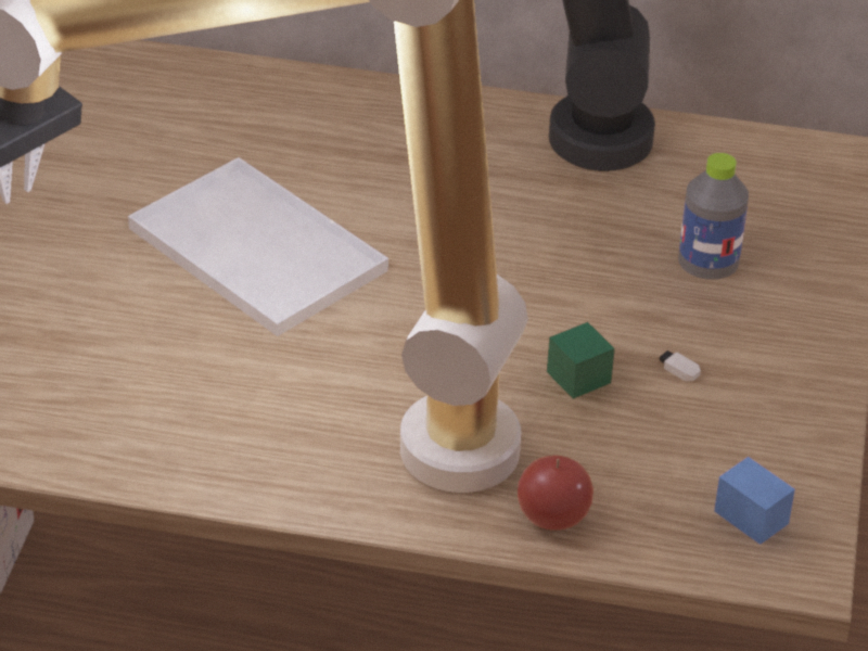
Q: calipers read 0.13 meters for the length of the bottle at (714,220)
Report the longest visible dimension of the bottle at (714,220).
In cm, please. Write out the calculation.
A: Real size: about 13.0 cm (your figure)
So the length is 13.0 cm.
